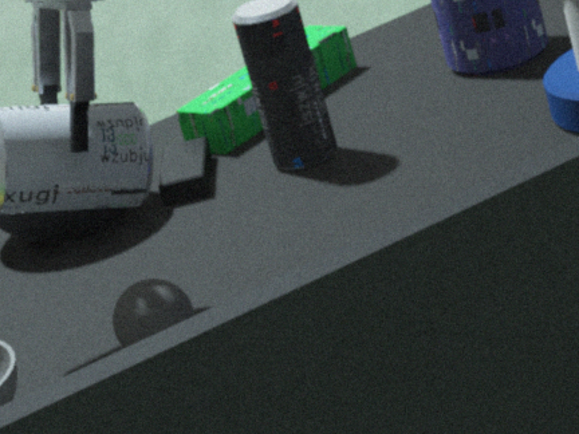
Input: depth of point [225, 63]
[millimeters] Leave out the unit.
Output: 4336
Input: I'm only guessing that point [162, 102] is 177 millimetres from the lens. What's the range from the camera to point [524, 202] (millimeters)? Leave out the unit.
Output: 1183
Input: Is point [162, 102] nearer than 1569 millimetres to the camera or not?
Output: No
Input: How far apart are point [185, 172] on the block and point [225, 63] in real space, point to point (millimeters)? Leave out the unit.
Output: 2370
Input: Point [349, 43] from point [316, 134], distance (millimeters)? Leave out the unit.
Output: 212
